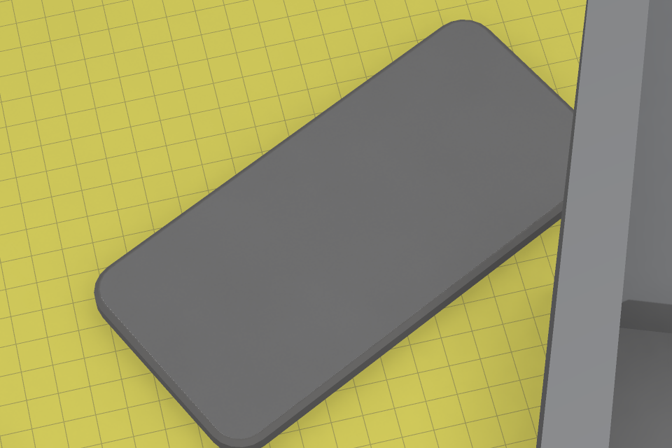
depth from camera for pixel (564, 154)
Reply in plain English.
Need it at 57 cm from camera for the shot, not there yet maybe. The camera is 75.3 cm from pixel (564, 154).
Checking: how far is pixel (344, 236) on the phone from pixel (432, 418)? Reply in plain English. They're about 6.5 cm apart.
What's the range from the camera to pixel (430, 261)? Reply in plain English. Approximately 73.6 cm.
